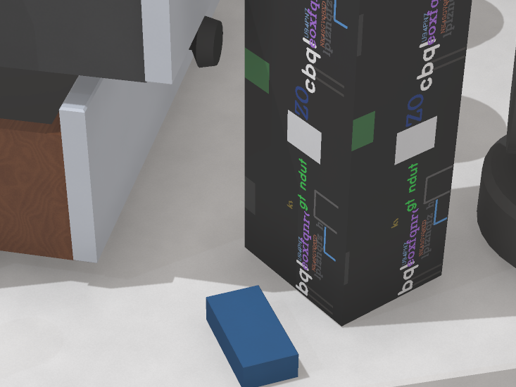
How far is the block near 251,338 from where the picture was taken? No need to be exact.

25 in

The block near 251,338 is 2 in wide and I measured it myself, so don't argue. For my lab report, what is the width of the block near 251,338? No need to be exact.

2 in

